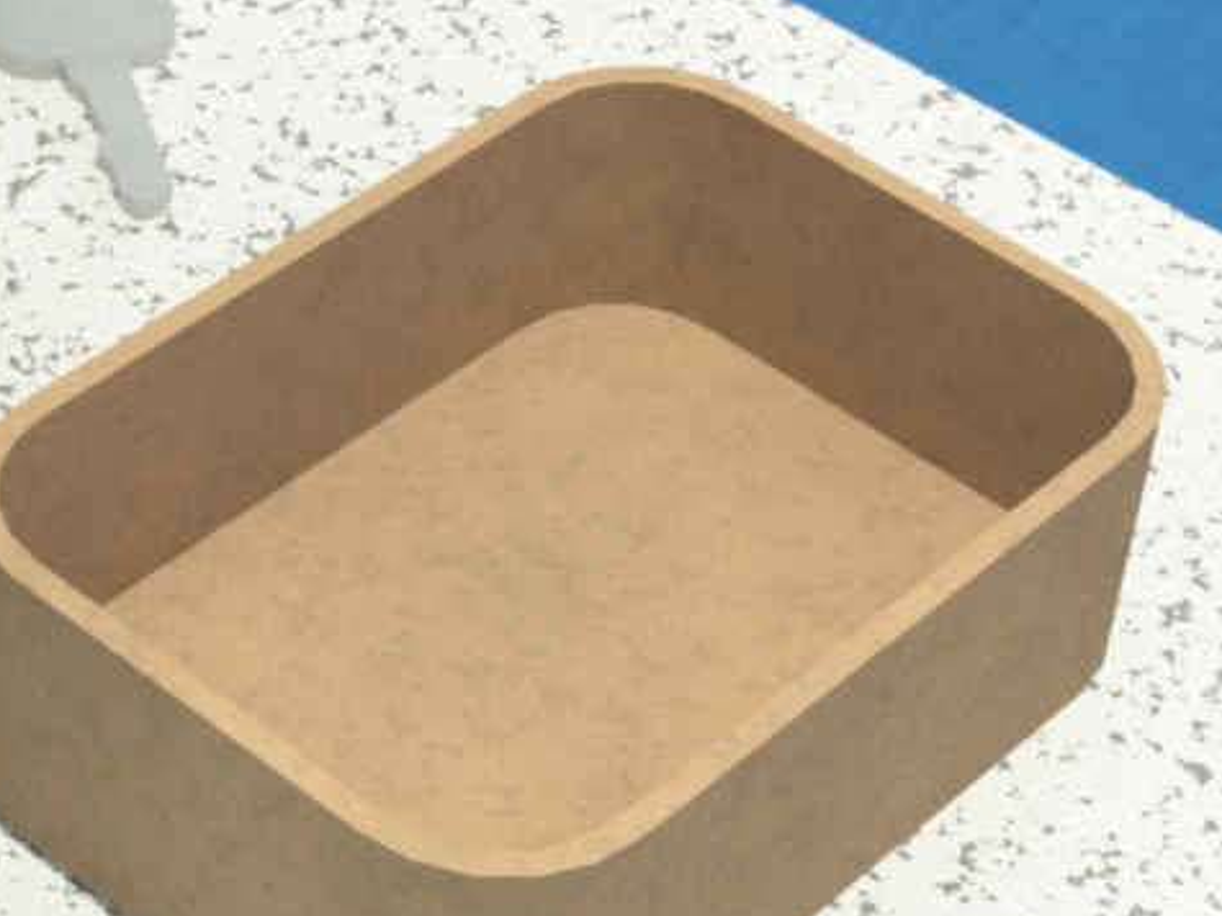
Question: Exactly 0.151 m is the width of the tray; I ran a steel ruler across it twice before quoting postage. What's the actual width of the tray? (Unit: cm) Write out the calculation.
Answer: Real span = 15.1 cm (as stated)
So the width is 15.1 cm.
